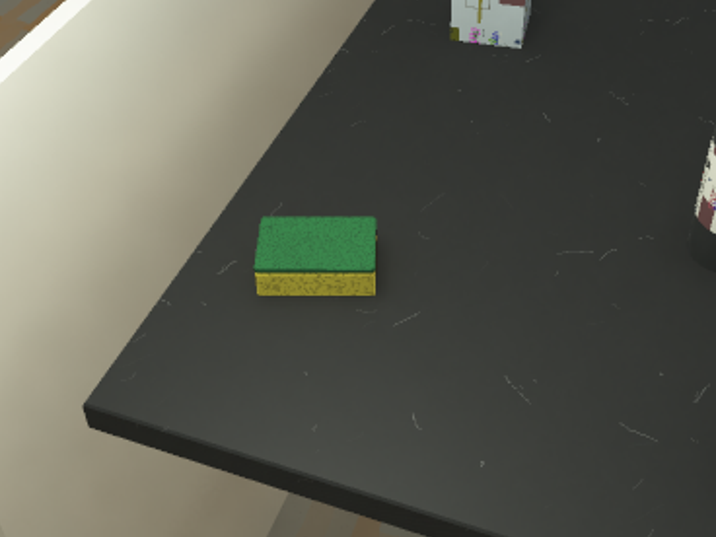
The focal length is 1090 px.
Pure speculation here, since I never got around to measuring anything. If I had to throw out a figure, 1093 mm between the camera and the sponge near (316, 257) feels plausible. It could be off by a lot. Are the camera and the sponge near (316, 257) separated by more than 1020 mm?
No
